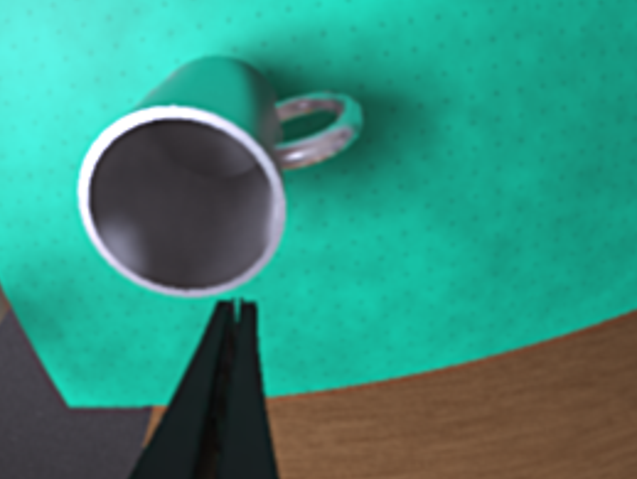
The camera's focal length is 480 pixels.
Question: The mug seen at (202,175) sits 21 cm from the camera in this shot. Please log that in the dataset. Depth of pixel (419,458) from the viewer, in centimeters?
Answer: 48.4

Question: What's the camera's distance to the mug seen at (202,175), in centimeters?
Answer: 21

